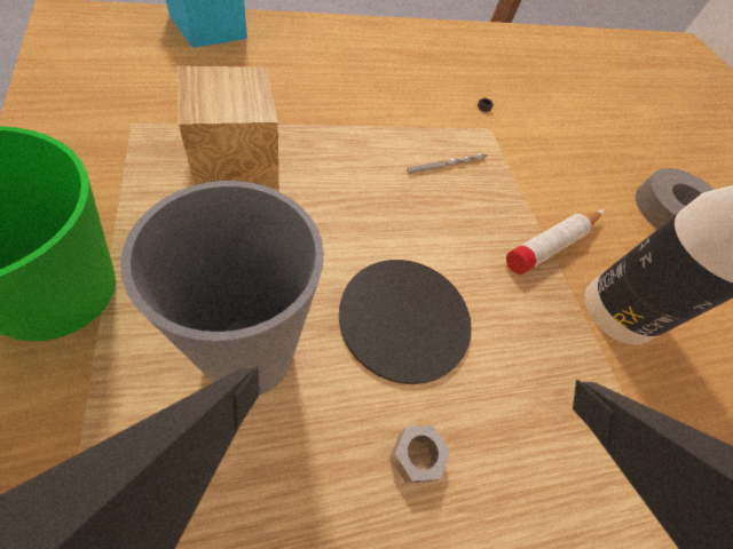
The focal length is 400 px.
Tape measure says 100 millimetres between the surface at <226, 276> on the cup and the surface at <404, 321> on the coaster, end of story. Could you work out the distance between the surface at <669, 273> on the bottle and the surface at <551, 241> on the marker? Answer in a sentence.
I get 69 millimetres.
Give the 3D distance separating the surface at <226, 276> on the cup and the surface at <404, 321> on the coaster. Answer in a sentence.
It's 100 millimetres, as stated.
